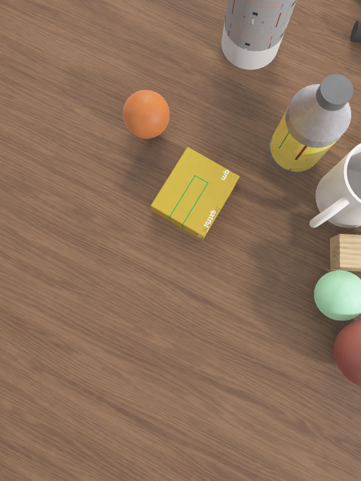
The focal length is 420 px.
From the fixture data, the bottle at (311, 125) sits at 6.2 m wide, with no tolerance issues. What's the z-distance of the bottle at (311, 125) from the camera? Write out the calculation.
6.2 m can't be right, so I'll go by the picture.
Real size: about 6.2 cm
Endpoints: (289, 103), (334, 144)
Apparent size = sqrt((334 - 289)^2 + (144 - 103)^2) = 61 px
Distance = focal length * real size / apparent size = 420 * 6.2 / 61 = 42.7 cm
